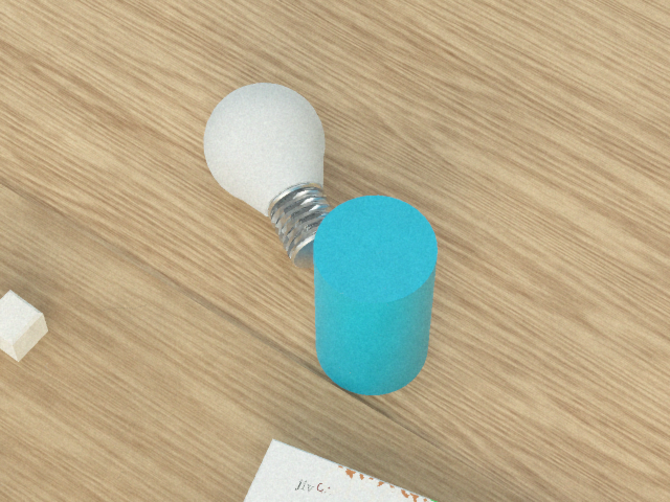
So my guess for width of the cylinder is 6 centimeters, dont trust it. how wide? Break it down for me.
Distance from the camera ≈ 67.5 cm
Endpoints: (314, 295), (432, 295)
Size in the image = 432 - 314 = 118 px
Focal length ≈ 1790 px
Actual size = distance from the camera * size in the image / focal length = 67.5 * 118 / 1790 = 4.4 cm
